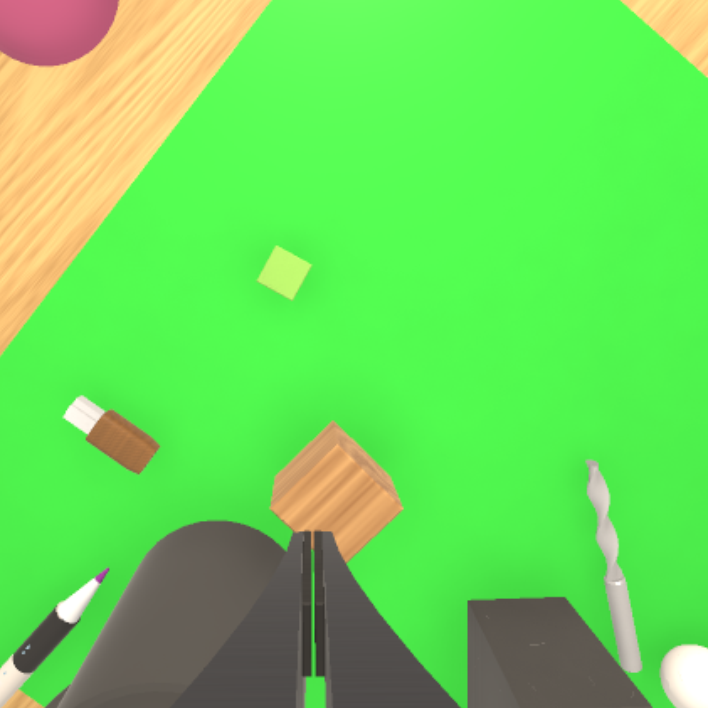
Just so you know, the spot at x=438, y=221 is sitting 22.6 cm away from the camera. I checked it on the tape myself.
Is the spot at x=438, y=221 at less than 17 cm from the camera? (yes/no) no
